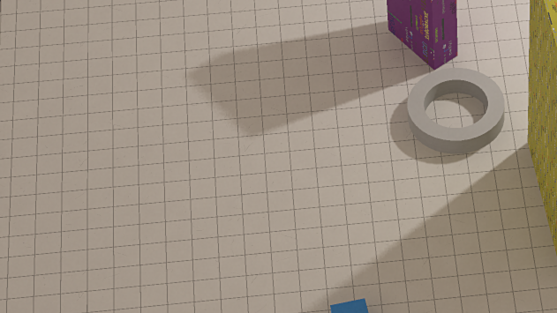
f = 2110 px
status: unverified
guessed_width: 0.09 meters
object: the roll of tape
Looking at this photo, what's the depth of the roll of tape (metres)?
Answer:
Somewhere near 2.46 meters.
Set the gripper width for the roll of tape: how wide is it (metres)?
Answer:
0.11 meters or so.
